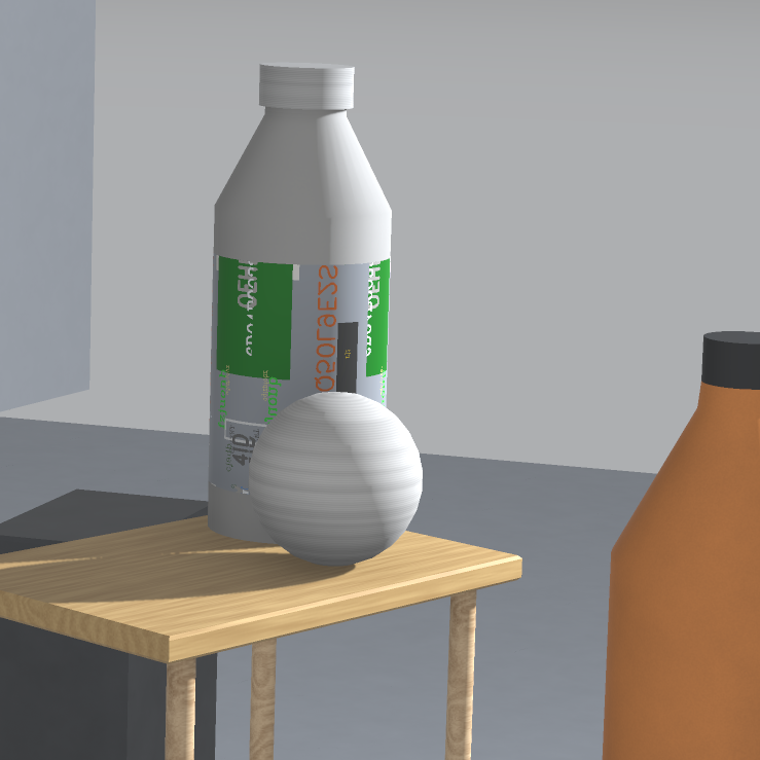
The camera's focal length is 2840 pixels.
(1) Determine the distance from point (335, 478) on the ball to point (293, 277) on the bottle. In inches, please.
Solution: 3
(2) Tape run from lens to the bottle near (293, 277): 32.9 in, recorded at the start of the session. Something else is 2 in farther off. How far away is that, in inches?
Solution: 34.9
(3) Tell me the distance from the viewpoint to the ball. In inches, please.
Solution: 31.3
